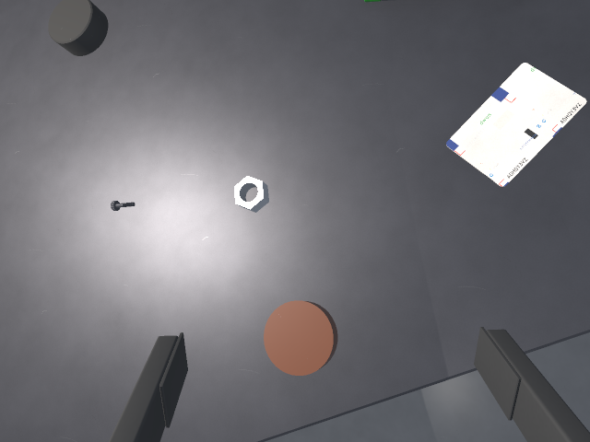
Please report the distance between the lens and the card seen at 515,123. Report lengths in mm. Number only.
309
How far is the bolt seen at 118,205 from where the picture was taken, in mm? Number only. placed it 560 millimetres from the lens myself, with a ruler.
560
